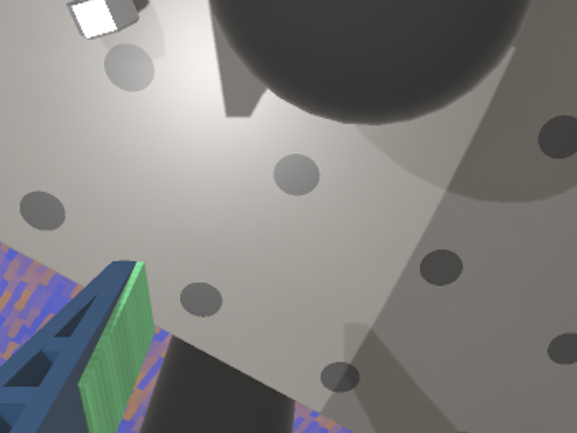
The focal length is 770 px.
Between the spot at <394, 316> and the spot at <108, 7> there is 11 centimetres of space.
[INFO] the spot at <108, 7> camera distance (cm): 17
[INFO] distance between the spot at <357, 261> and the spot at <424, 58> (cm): 9
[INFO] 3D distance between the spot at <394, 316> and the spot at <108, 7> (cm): 11
